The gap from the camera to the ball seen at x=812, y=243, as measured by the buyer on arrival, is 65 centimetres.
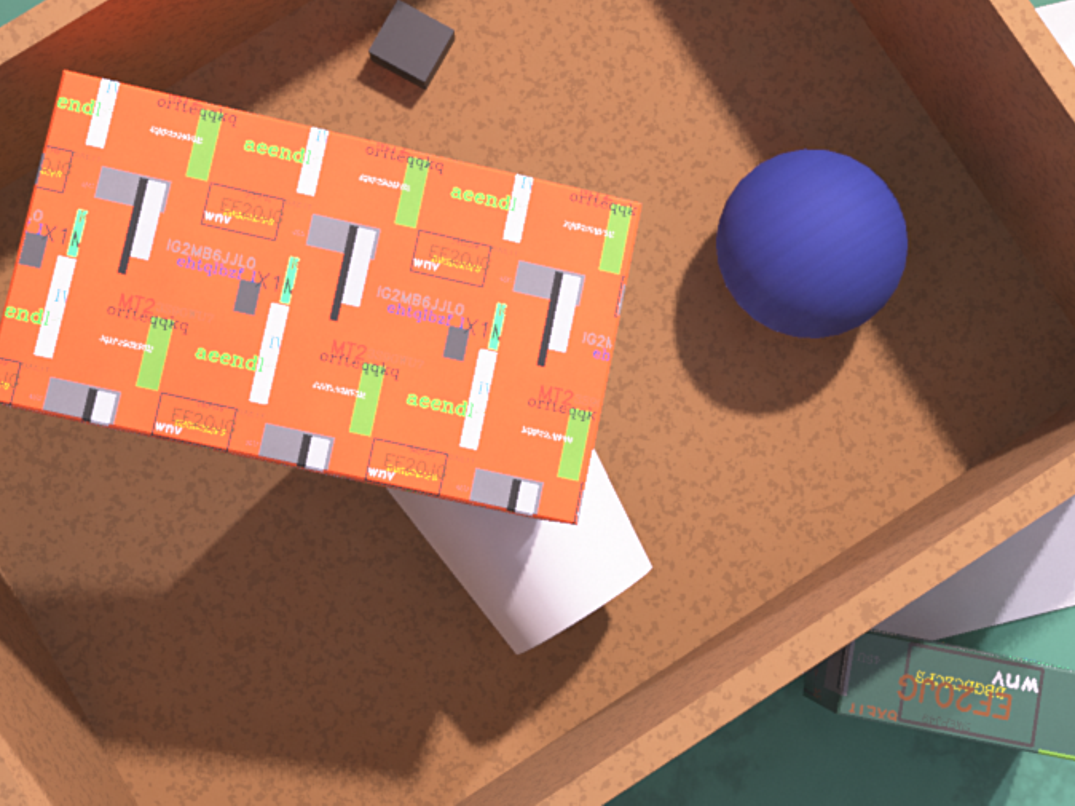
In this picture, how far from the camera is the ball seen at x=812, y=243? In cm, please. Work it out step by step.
Depth ≈ 65.0 cm (from the question)
So the depth is 65.0 cm.
